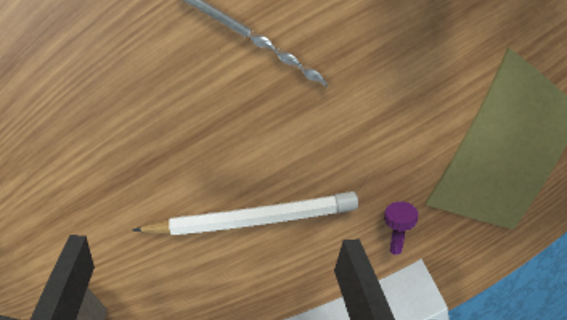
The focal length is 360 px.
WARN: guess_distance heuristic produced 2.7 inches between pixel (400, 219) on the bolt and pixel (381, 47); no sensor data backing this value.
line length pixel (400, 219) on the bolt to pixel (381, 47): 3.5 inches
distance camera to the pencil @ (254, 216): 6.9 inches
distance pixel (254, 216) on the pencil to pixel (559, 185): 9.3 inches
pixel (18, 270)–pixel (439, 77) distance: 11.2 inches
